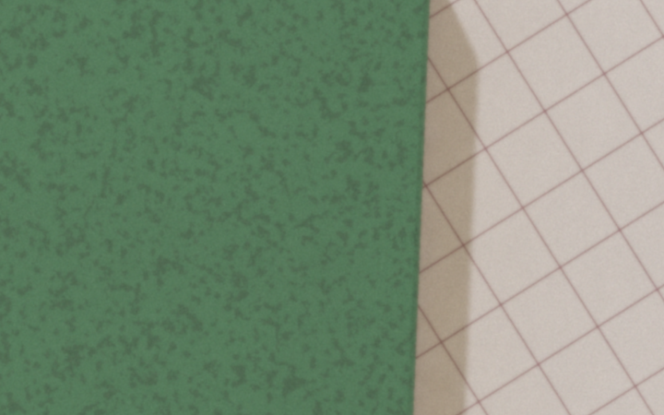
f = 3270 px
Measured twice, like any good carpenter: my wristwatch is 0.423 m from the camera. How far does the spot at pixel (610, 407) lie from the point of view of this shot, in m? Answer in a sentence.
Relative to the camera, the spot at pixel (610, 407) sits at a depth of 0.536 m.

